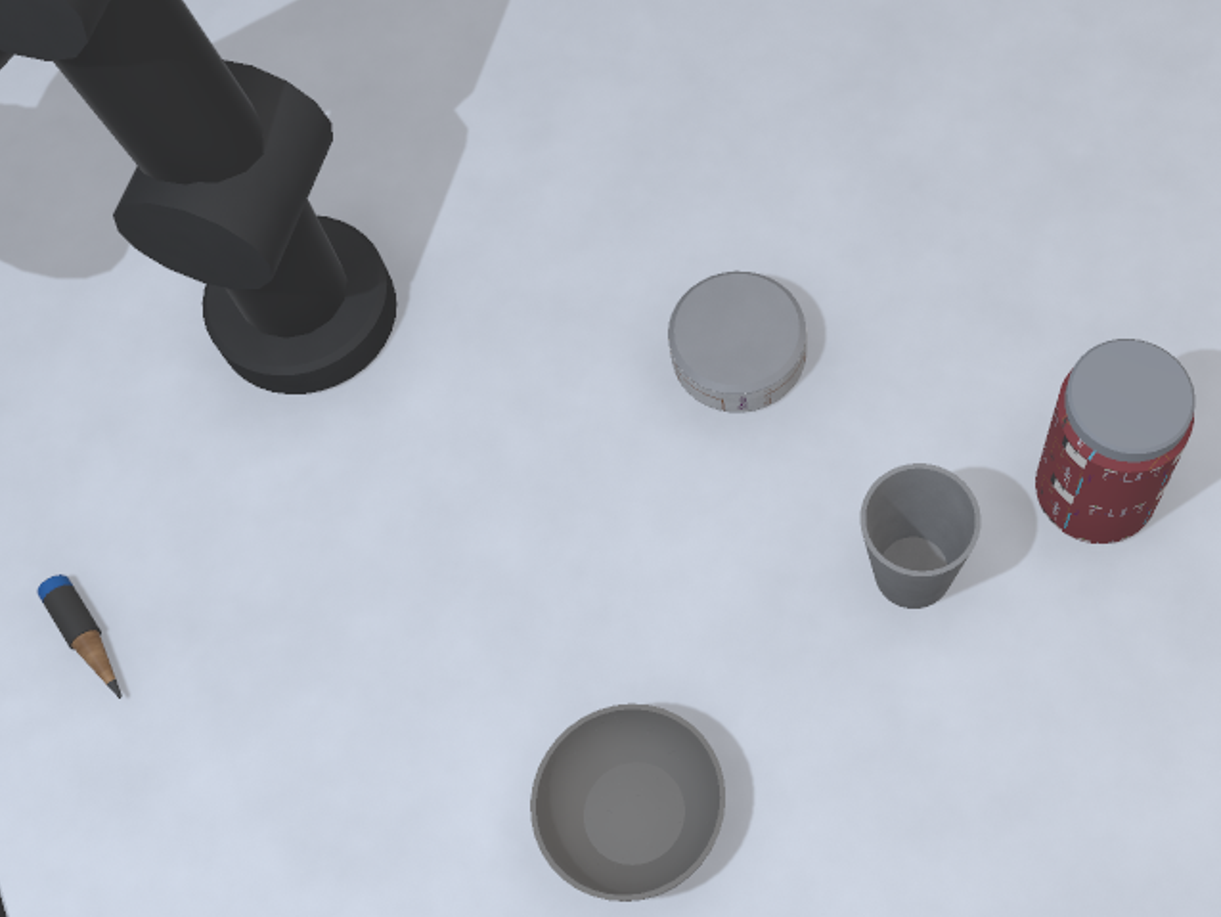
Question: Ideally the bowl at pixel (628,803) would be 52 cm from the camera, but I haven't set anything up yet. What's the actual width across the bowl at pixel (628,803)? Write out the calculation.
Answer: Depth ≈ 92.0 cm
Edges: (531, 803), (724, 803)
Size in pixels = 724 − 531 = 193 px
Focal length ≈ 1690 px
Physical size = depth × size in pixels ÷ focal length = 92.0 × 193 ÷ 1690 = 10.5 cm
